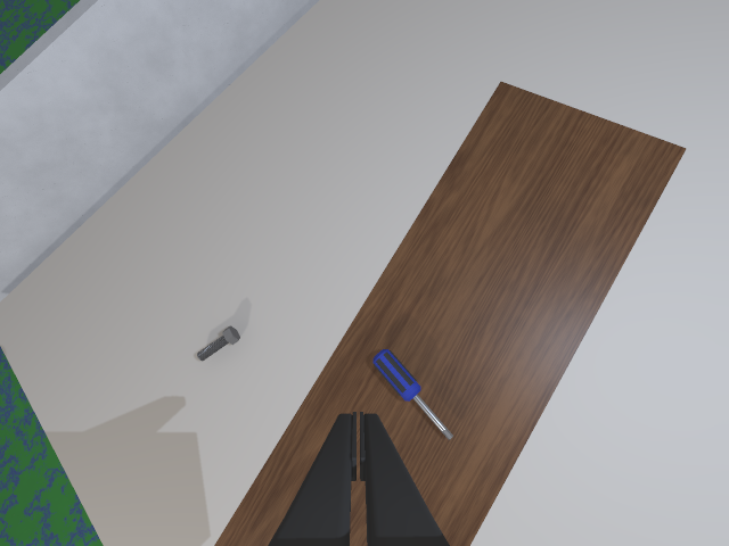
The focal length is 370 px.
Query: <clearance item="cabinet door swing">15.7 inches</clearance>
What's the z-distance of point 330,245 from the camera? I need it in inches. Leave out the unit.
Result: 17.6
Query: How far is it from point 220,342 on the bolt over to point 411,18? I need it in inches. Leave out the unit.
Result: 19
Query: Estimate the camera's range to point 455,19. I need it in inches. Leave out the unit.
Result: 19.1
